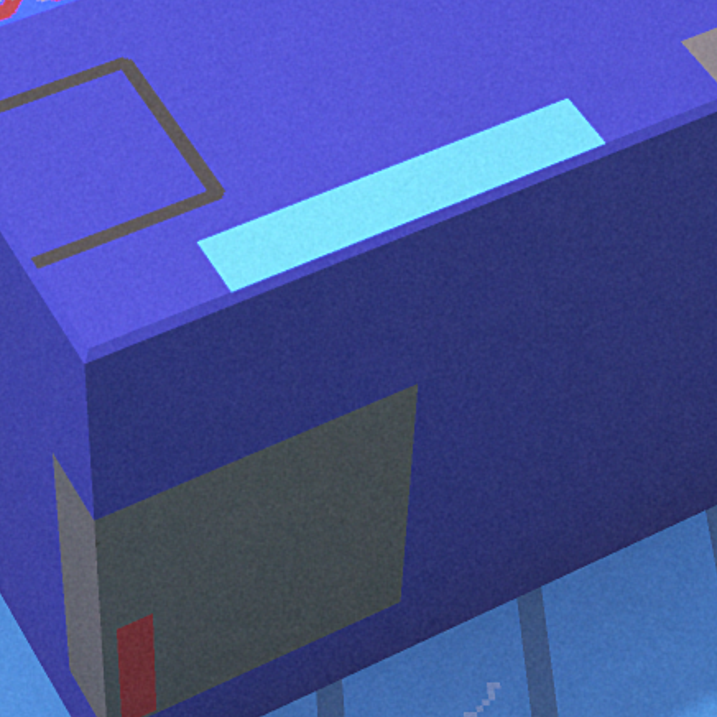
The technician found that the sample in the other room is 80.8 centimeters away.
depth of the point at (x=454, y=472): 28.8 centimeters
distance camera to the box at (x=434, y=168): 25.8 centimeters
